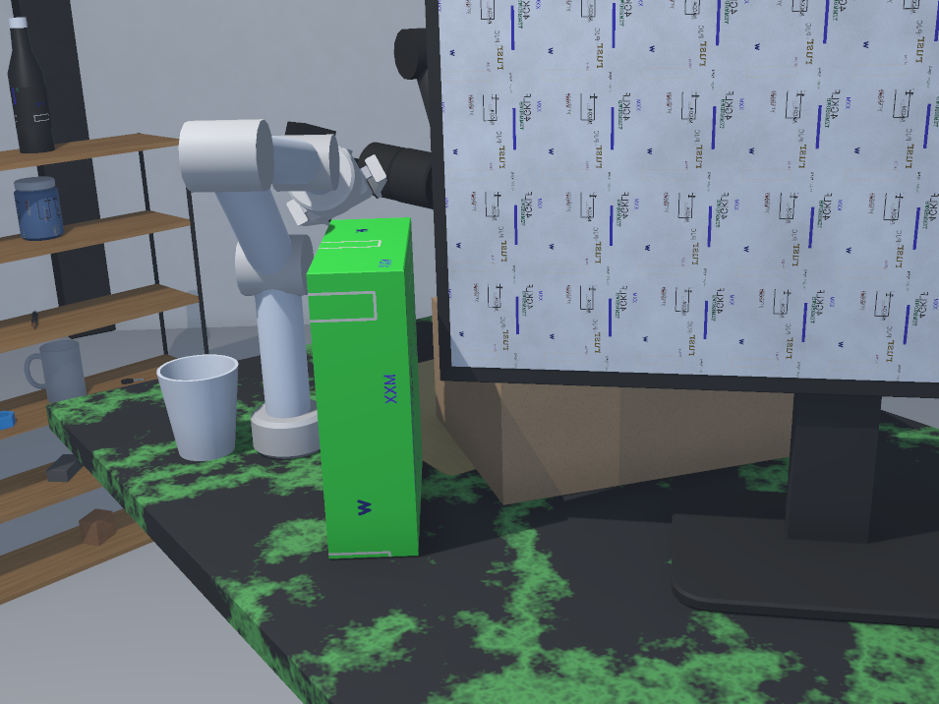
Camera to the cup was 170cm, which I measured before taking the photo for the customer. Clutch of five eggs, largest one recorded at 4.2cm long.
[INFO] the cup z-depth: 170cm
